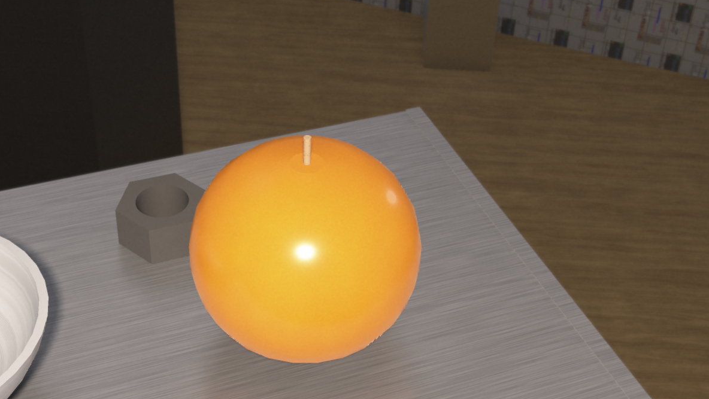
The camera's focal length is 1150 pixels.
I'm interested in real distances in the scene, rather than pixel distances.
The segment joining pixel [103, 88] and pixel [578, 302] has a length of 1299 millimeters.
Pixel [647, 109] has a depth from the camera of 3072 millimeters.
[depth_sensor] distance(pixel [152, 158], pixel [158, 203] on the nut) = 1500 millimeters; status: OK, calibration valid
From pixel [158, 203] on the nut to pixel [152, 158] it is 1500 millimeters.
